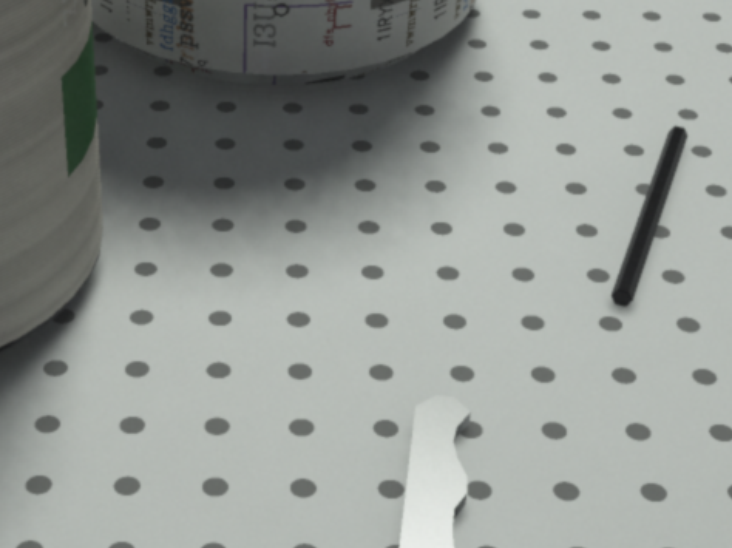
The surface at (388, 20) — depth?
Maybe 12.7 inches.
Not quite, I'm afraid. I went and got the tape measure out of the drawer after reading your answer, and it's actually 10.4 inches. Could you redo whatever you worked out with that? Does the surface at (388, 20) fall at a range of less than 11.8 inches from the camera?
yes
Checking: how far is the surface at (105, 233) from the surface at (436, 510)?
Straight line: 2.8 inches.
